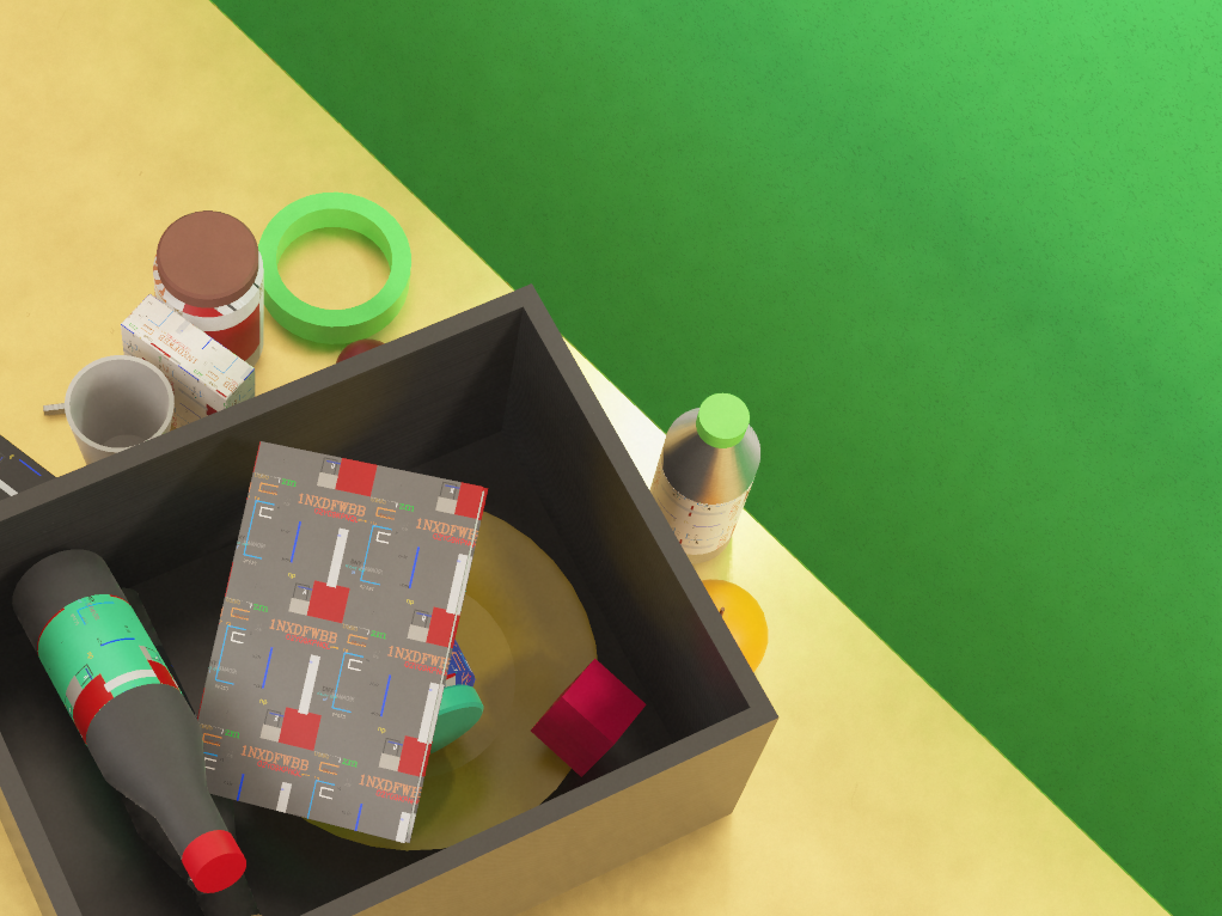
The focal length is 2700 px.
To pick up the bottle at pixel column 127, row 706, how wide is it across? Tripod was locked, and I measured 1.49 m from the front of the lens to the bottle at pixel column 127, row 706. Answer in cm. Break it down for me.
Distance ~ 149.0 cm, as given
Endpoints: (89, 748), (183, 696)
Apparent span = sqrt((183 - 89)**2 + (748 - 696)**2) = 107 px
Physical span = distance * apparent span / focal length = 149.0 * 107 / 2700 = 5.9 cm
